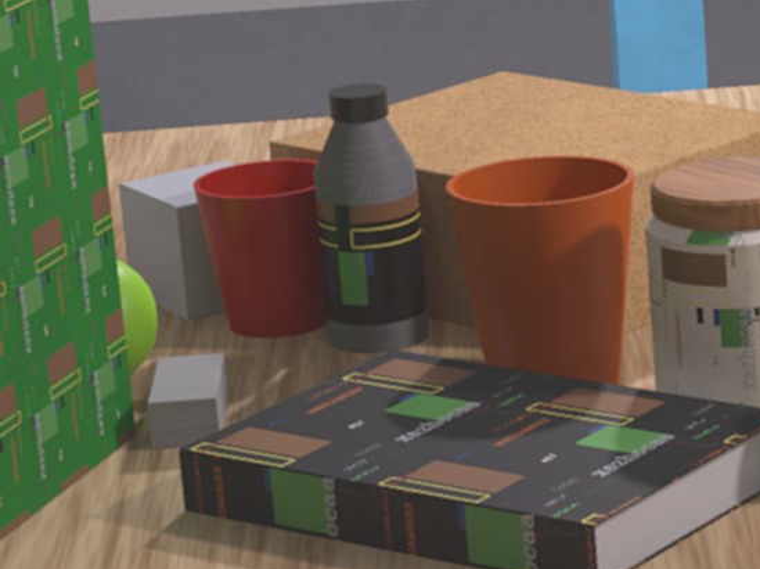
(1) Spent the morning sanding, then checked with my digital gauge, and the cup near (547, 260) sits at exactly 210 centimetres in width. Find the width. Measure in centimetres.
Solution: It looks closer to 8 centimetres, so I'd double-check that 210 centimetres.
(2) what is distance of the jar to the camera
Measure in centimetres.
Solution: 160 centimetres.
